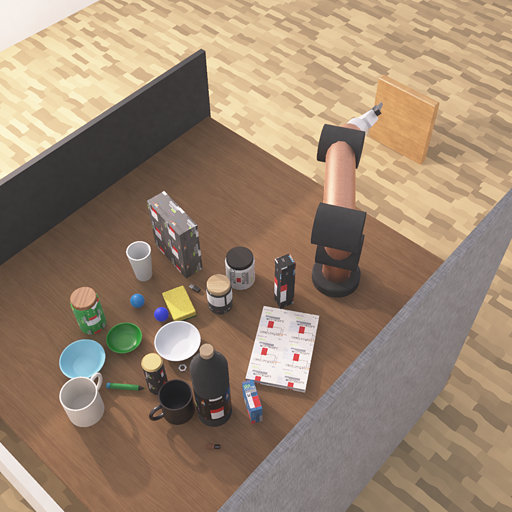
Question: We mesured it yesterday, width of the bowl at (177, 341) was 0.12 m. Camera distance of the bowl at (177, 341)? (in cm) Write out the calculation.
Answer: Physical size = 12.0 cm (your figure)
Endpoints: (154, 341), (200, 341)
Size in the image = 200 - 154 = 46 px
Focal length ~ 680 px
Distance from the camera = focal length * physical size / size in the image = 680 * 12.0 / 46 = 177.4 cm
